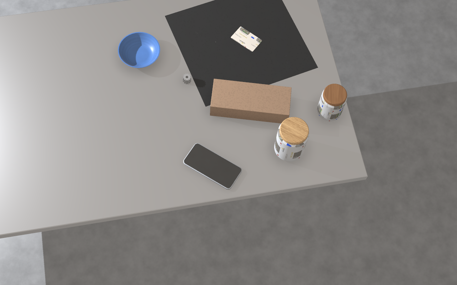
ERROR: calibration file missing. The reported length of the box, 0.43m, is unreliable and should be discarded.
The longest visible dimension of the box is 0.23m.
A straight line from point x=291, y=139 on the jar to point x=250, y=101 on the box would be 0.2m long.
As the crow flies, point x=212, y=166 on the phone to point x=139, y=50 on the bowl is 0.45m.
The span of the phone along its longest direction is 0.16m.
